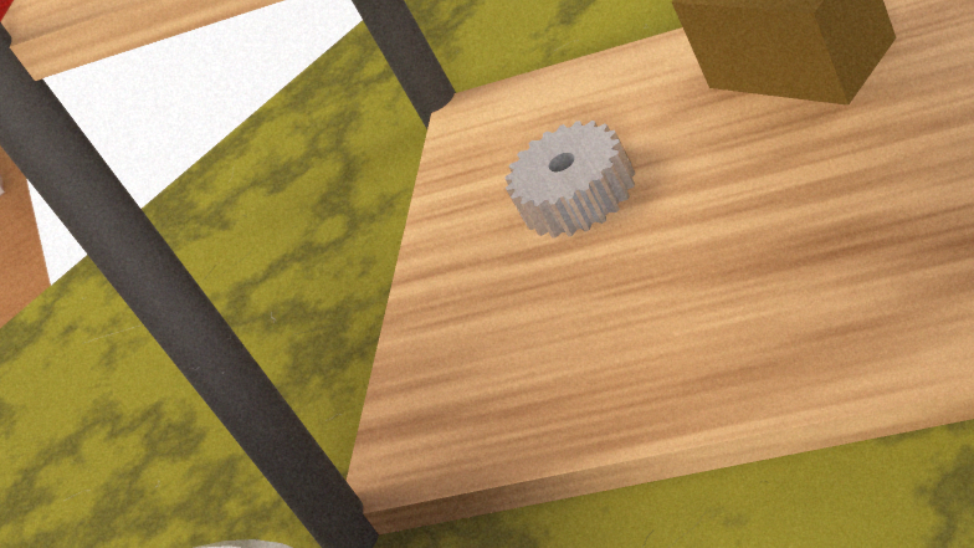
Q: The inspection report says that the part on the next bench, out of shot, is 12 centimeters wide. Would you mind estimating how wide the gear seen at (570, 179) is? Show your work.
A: Distance ≈ 44.7 cm
Endpoints: (517, 207), (624, 150)
Apparent size = √((624 − 517)² + (207 − 150)²) = 121 px
Focal length ≈ 1580 px
Real size = distance × apparent size ÷ focal length = 44.7 × 121 ÷ 1580 = 3.4 cm
